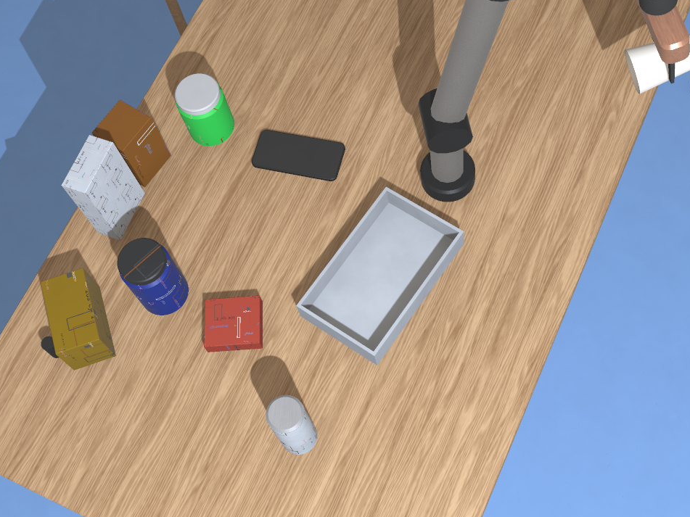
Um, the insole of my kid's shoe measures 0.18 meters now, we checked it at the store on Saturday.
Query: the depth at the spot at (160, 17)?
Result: 2.95 meters
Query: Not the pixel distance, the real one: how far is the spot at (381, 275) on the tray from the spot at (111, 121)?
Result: 0.49 meters
